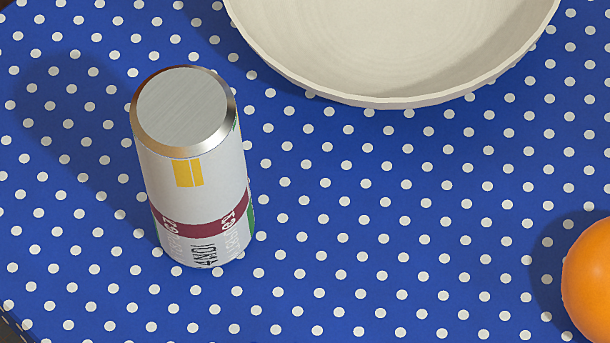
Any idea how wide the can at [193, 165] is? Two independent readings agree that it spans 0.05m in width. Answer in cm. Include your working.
Real span = 5.0 cm (your figure)
Answer: 5.0 cm
